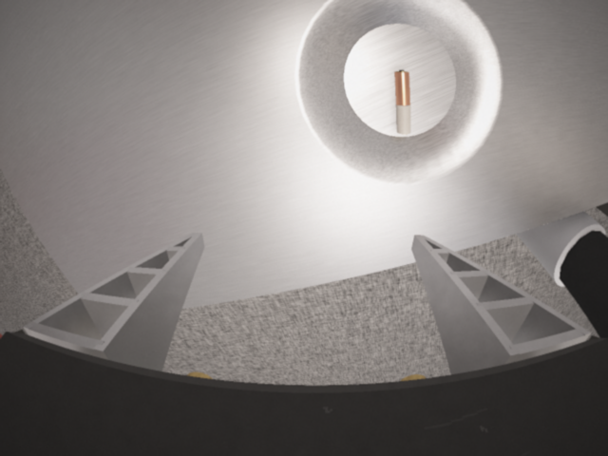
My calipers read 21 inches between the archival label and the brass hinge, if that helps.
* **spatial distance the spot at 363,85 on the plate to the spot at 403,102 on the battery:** 1.2 inches
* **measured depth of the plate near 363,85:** 7.3 inches
